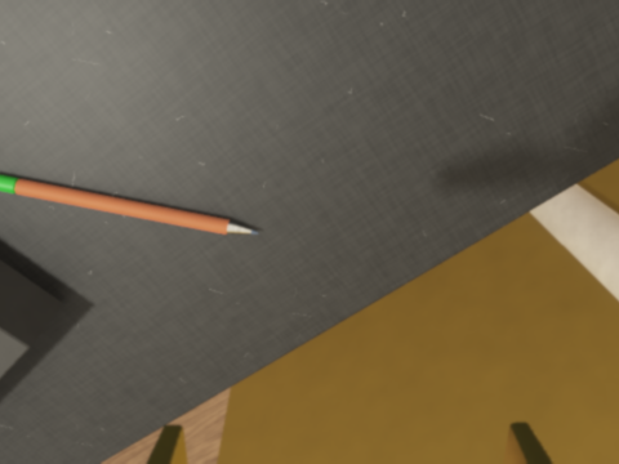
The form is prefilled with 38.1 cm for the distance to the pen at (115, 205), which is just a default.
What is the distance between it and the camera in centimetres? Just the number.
27.5

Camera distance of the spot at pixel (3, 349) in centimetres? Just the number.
27

